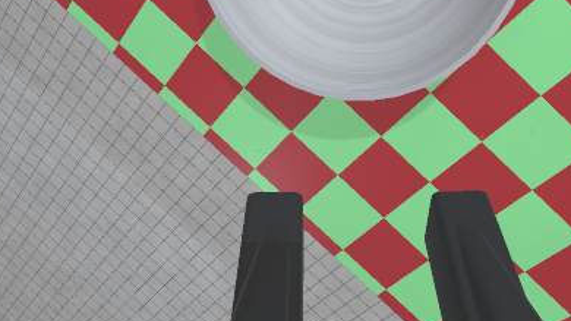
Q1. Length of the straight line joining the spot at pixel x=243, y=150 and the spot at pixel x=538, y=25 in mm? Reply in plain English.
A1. roughly 202 mm

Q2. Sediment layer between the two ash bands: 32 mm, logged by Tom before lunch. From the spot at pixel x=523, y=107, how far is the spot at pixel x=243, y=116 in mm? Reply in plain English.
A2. I'd say 176 mm.

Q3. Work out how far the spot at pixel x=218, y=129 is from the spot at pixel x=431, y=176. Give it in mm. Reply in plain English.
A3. Just about 147 mm.

